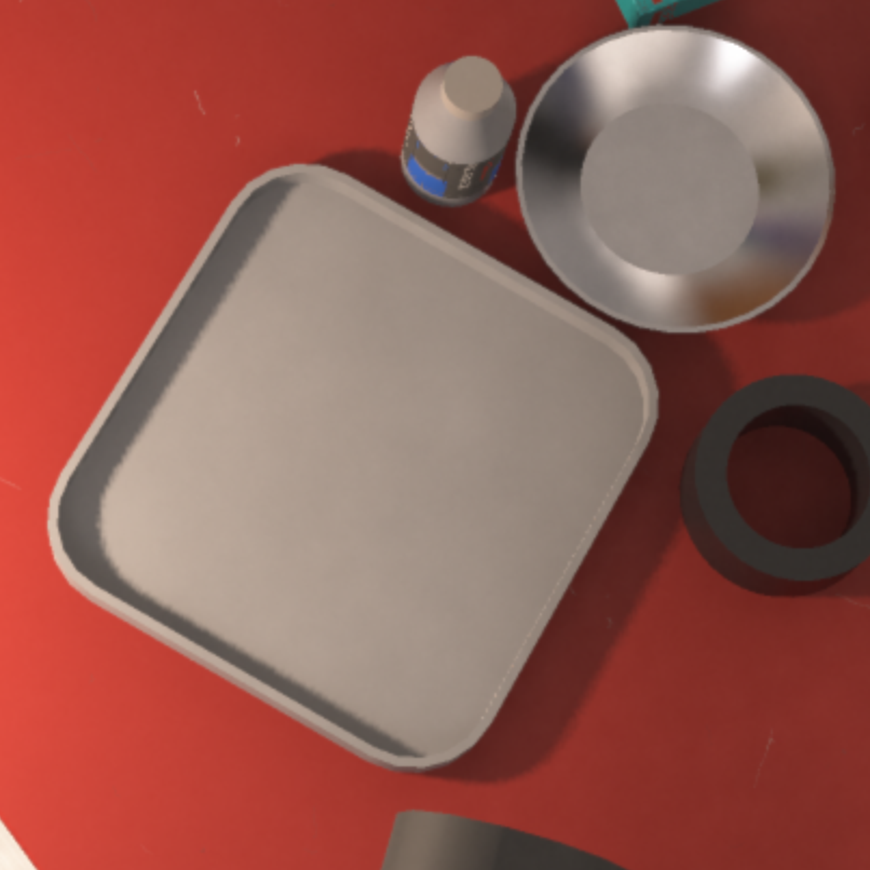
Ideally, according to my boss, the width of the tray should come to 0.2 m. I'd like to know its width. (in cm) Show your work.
Depth ~ 161.8 cm
Edge pixels: (142, 344), (563, 586)
Span in pixels = sqrt((563 - 142)**2 + (586 - 344)**2) = 486 px
Focal length ~ 3110 px
True span = depth * span in pixels / focal length = 161.8 * 486 / 3110 = 25.3 cm
